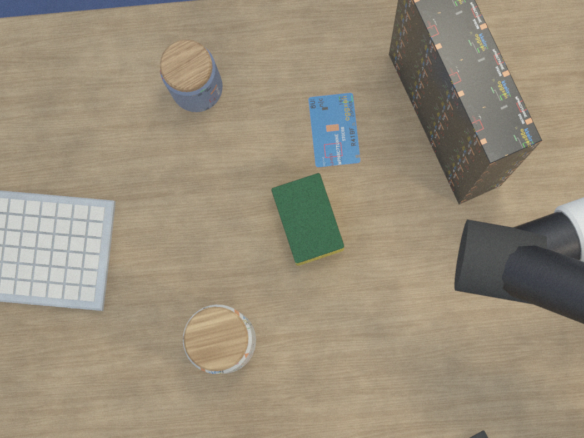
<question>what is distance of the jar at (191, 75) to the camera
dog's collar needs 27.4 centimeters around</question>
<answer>~131.8 centimeters</answer>
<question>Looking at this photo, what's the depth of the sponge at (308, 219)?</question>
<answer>~136.7 centimeters</answer>
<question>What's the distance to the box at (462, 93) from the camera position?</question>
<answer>~112.6 centimeters</answer>
